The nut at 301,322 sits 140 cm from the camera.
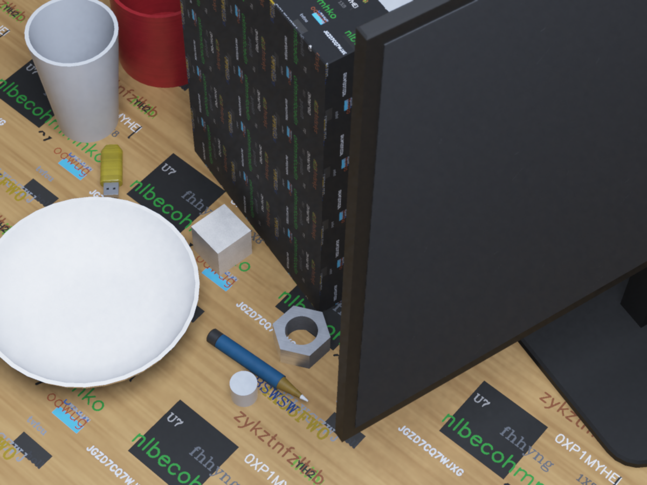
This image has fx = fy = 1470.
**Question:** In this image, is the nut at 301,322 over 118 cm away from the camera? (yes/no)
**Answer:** yes

